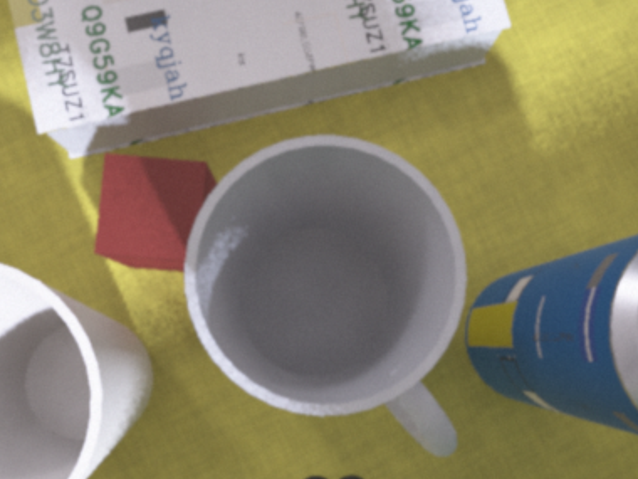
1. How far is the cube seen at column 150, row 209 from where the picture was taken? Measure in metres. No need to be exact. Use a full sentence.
The depth of the cube seen at column 150, row 209 is 0.21 metres.
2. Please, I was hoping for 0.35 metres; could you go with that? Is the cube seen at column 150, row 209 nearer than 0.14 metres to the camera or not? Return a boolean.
False
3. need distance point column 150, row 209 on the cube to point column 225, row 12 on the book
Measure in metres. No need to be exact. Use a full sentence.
The straight-line distance between point column 150, row 209 on the cube and point column 225, row 12 on the book is 0.1 metres.
